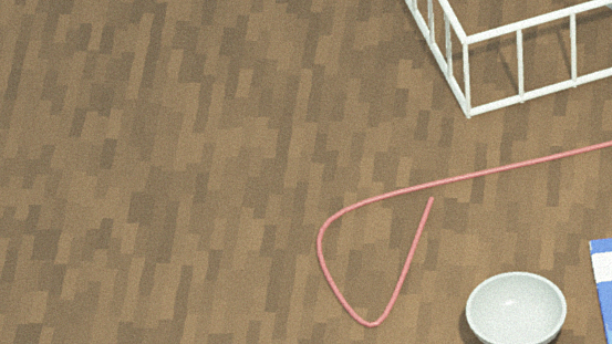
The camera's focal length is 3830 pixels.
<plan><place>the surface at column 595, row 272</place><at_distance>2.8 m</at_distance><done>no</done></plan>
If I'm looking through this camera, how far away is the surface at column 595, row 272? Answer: 3.16 m.
